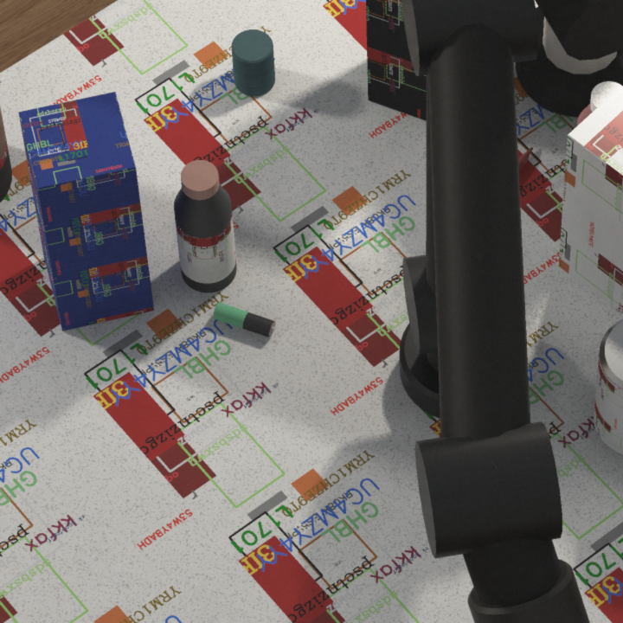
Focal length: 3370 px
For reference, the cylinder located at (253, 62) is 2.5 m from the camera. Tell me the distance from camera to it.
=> 2.5 m
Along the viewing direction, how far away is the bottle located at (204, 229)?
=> 2.37 m
